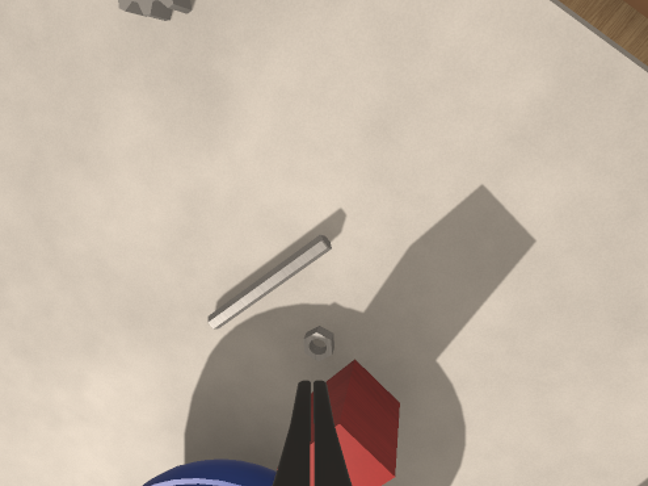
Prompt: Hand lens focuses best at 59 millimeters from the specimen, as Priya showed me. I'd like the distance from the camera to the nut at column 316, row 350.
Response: 216 millimeters

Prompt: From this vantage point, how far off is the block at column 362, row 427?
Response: 185 millimeters

